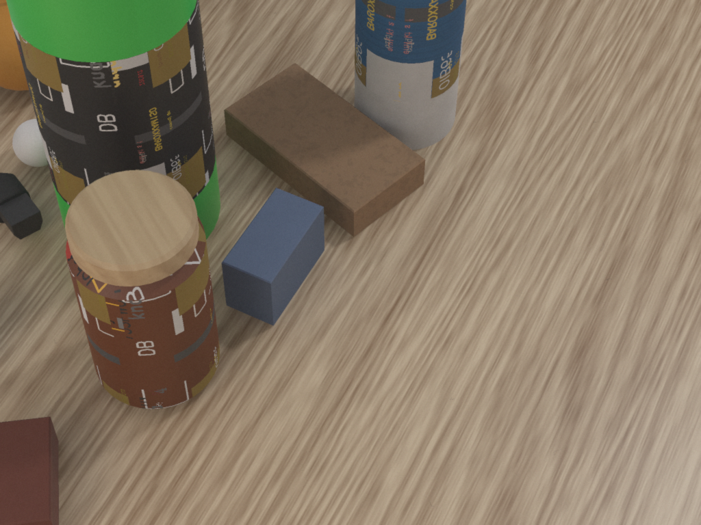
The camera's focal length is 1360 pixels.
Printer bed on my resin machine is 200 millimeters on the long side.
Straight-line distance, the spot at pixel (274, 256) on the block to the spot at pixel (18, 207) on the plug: 152 millimeters.
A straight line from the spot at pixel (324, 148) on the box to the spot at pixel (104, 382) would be 184 millimeters long.
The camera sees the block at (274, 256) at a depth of 693 millimeters.
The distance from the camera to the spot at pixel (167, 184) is 617 millimeters.
